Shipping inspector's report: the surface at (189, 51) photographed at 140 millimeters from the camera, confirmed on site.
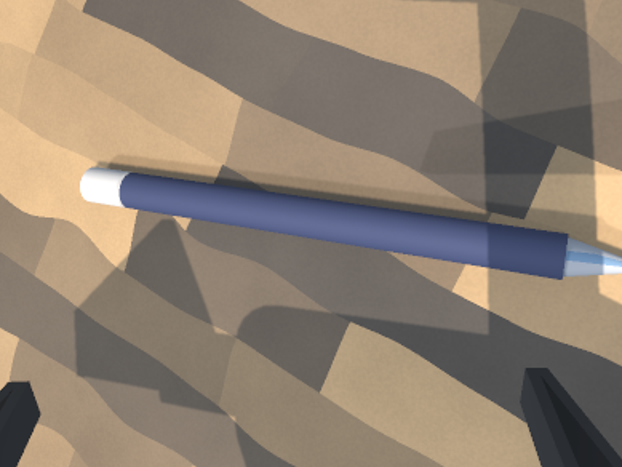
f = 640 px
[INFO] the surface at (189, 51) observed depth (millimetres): 140
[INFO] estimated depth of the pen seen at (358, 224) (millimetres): 121
